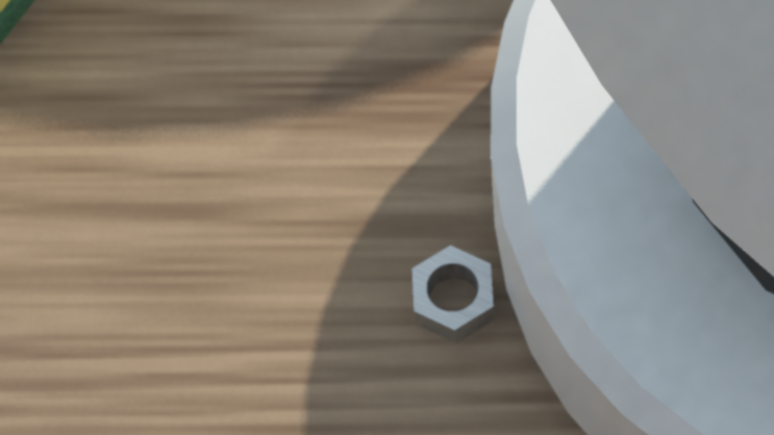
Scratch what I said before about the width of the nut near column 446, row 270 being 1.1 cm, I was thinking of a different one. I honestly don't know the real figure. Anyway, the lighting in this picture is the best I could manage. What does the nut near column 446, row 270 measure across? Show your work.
Distance from the camera ~ 33.1 cm
Opposite edges: (414, 296), (492, 292)
Apparent span = sqrt((492 - 414)**2 + (296 - 292)**2) = 78 px
Focal length ~ 2040 px
True span = distance from the camera * apparent span / focal length = 33.1 * 78 / 2040 = 1.3 cm
